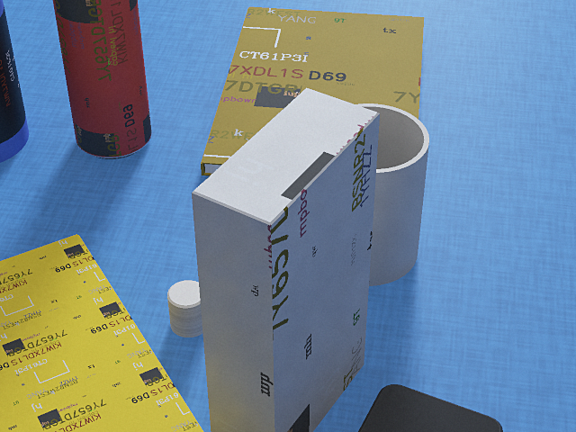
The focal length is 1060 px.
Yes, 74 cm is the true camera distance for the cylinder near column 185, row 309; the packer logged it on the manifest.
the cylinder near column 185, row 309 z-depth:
74 cm
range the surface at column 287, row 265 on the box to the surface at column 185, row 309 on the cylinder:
19.4 cm
